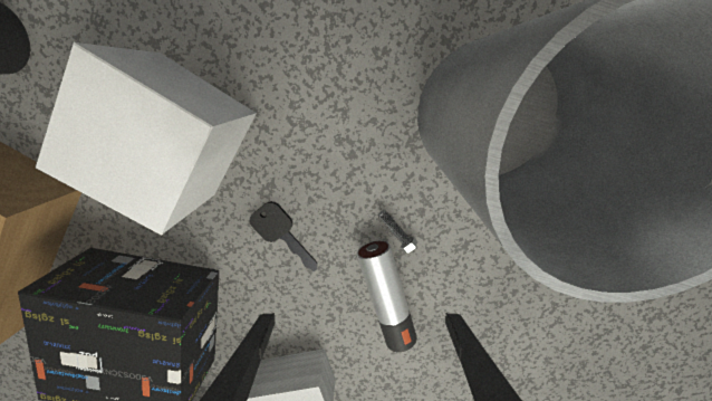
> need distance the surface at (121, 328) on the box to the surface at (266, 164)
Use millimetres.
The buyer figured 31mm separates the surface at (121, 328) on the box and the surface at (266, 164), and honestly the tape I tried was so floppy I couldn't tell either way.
115mm
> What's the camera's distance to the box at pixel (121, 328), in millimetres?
177mm
